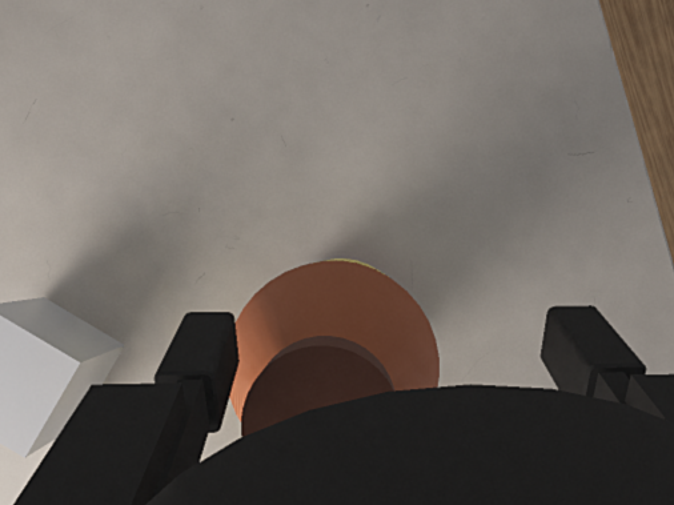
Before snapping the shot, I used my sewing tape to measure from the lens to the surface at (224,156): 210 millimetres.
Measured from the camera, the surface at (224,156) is 210 millimetres away.
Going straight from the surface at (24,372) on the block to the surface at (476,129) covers 169 millimetres.
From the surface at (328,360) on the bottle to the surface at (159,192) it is 152 millimetres.
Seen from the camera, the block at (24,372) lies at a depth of 177 millimetres.
